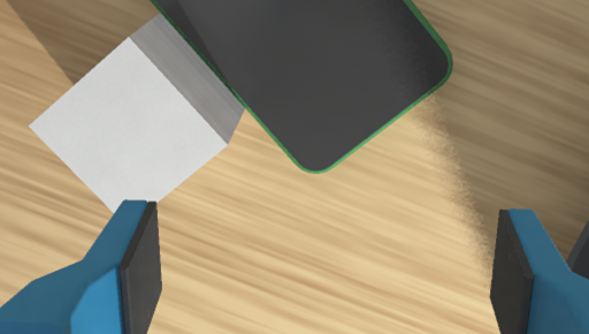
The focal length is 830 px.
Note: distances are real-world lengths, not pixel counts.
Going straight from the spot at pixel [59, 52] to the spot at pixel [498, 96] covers 177 mm.
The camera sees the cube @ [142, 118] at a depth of 289 mm.
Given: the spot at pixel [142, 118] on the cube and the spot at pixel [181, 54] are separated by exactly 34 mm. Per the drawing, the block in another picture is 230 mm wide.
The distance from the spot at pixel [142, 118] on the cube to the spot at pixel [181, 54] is 34 mm.
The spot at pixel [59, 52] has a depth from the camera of 336 mm.
